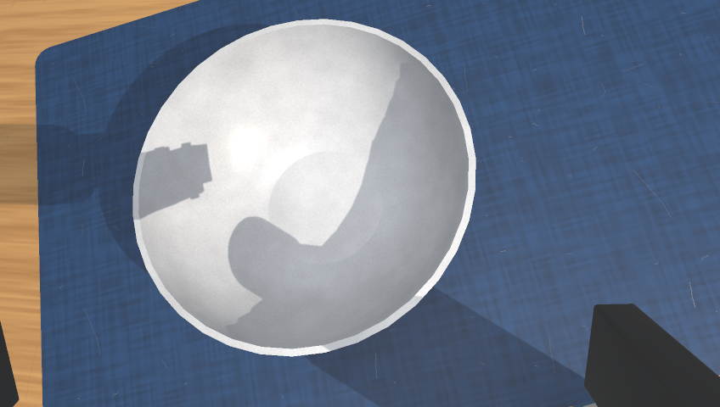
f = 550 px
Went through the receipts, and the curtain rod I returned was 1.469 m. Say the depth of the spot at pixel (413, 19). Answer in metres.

0.325 m.

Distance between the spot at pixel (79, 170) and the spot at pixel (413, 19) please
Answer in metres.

0.223 m.

